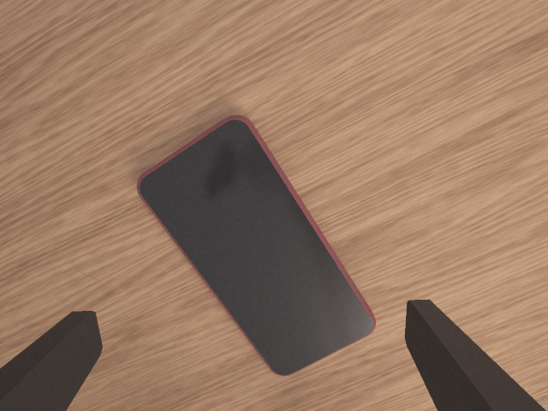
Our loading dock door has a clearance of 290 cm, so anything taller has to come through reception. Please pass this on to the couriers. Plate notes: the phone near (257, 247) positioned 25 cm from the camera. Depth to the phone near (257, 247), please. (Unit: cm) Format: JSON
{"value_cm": 25}

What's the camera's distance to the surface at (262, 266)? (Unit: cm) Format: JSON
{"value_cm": 25.4}

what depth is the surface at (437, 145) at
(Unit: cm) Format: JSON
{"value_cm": 23.9}

